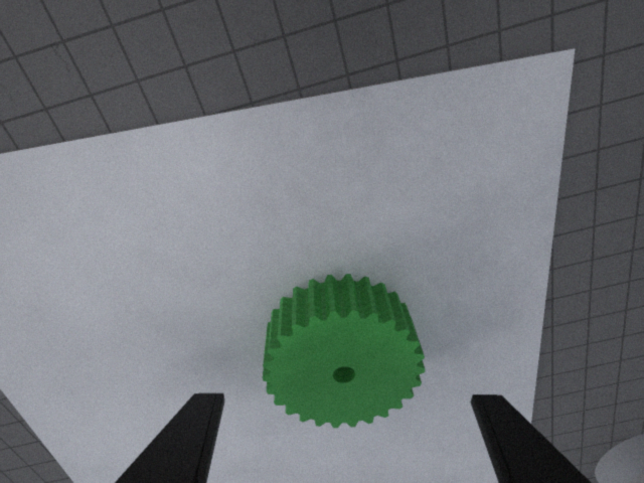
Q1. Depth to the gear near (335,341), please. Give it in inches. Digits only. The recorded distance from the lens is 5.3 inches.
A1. 5.3

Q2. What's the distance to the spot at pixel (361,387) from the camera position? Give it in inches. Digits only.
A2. 5.7

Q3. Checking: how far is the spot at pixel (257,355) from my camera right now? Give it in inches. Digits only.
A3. 6.4

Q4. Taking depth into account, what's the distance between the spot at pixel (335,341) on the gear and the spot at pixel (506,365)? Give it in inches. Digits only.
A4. 3.2

